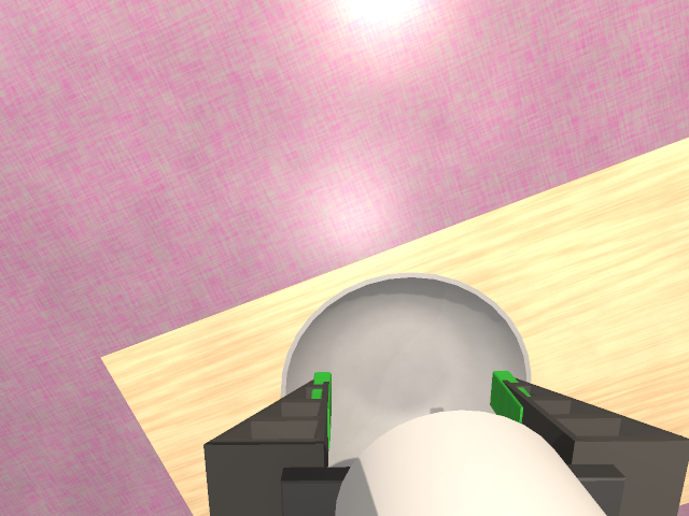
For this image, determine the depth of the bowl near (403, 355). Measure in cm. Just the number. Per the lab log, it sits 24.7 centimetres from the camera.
24.7
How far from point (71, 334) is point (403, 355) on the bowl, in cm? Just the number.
22
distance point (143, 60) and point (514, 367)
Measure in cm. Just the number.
27.9
